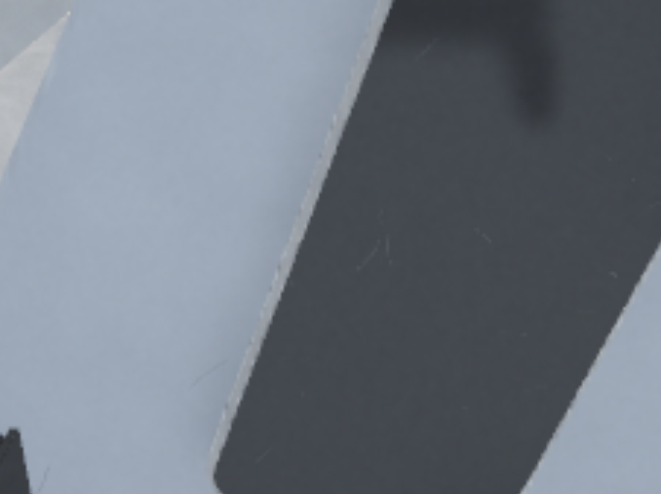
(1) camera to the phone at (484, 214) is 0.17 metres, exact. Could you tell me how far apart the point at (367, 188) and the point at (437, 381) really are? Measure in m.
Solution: 0.042 metres
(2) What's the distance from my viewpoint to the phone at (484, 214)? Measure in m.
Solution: 0.17 metres
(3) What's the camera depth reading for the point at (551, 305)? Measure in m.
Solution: 0.178 metres
